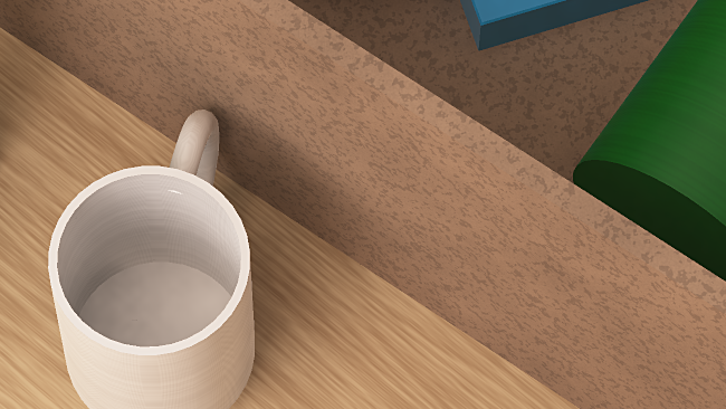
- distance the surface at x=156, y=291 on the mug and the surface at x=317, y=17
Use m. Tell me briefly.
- roughly 0.12m
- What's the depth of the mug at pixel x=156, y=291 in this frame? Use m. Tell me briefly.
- Maybe 1.41m.
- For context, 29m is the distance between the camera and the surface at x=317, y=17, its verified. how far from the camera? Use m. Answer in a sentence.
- It looks closer to 1.45m, so I'd double-check that 29m.
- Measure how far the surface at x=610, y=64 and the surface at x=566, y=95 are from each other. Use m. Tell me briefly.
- Straight line: 0.02m.
